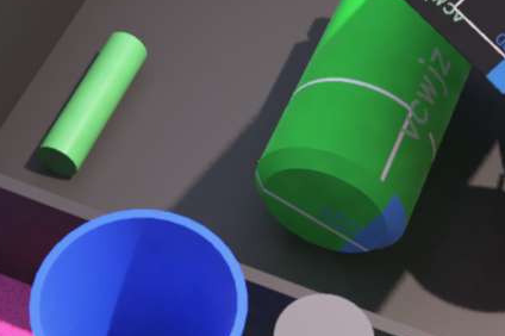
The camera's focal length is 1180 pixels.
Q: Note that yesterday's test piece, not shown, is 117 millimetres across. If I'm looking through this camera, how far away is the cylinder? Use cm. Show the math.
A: Real size ~ 1.8 cm
Edges: (75, 93), (110, 114)
Apparent size = sqrt((110 - 75)**2 + (114 - 93)**2) = 41 px
Distance from the camera = focal length * real size / apparent size = 1180 * 1.8 / 41 = 51.8 cm
